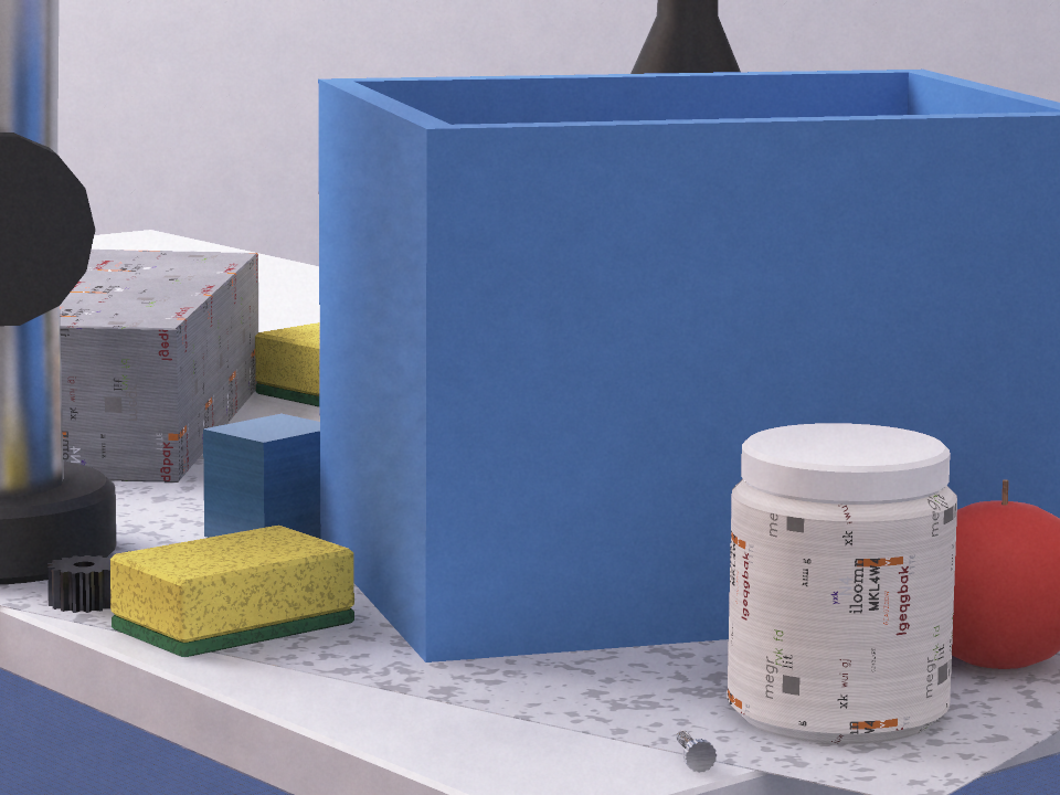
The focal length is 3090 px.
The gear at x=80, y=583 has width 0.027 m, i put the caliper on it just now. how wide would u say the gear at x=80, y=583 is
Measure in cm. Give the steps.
Physical size ≈ 2.7 cm (as stated)
So the width is 2.7 cm.
